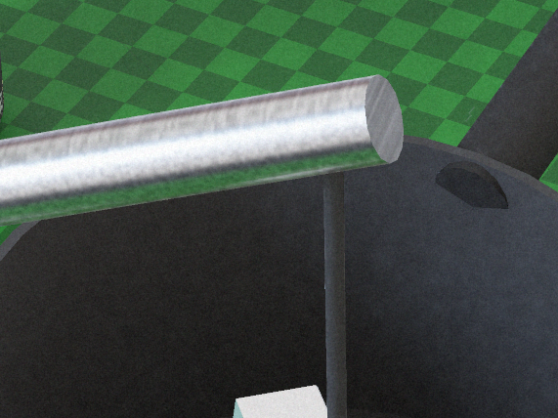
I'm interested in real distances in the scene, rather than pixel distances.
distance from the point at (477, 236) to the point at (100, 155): 17 inches.
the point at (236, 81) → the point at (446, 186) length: 7 inches.
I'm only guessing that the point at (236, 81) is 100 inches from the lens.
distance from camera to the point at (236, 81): 49 inches.
